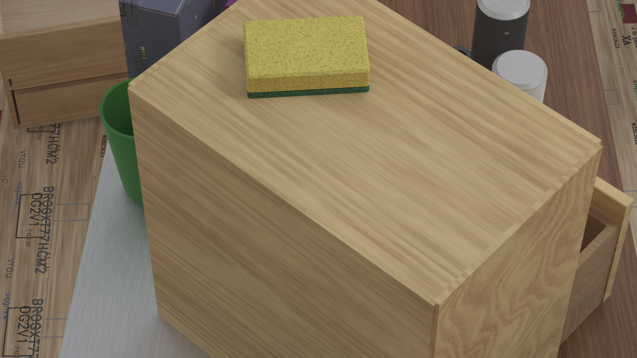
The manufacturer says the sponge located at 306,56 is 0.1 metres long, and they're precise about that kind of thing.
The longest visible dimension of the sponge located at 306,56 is 0.1 metres.
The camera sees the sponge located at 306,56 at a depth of 1.3 metres.
